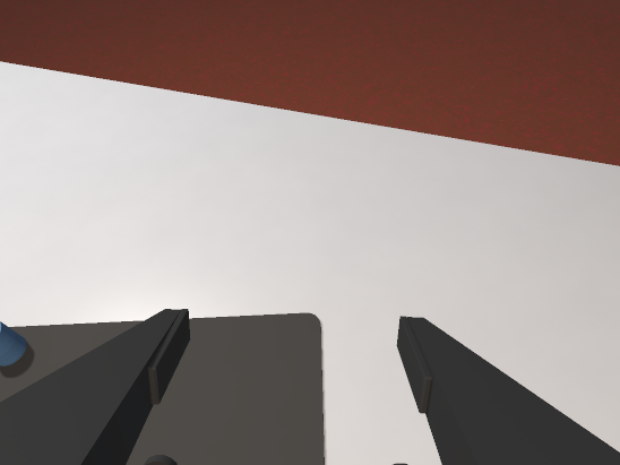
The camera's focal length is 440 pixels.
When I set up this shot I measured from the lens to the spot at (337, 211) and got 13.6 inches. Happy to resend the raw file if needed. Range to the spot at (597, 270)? 11.6 inches
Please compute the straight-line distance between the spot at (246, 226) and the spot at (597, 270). 9.7 inches
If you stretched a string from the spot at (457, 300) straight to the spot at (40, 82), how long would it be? 19.7 inches
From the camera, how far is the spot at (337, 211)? 13.6 inches
